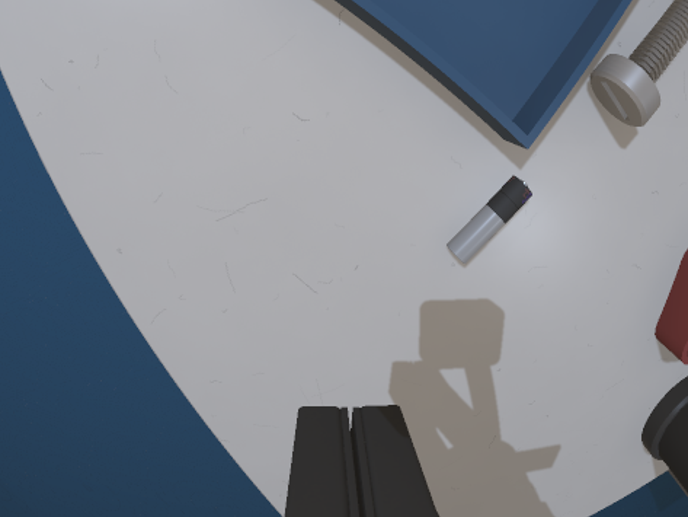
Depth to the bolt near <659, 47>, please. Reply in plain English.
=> The camera sees the bolt near <659, 47> at a depth of 18 cm.
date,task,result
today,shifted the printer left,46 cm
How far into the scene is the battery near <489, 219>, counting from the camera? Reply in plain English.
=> The battery near <489, 219> has a depth from the camera of 22.1 cm.
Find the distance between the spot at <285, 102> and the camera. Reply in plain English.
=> The camera is separated from the spot at <285, 102> by 20.1 cm.
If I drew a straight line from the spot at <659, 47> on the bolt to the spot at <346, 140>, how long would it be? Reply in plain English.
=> The segment joining the spot at <659, 47> on the bolt and the spot at <346, 140> has a length of 17.1 cm.
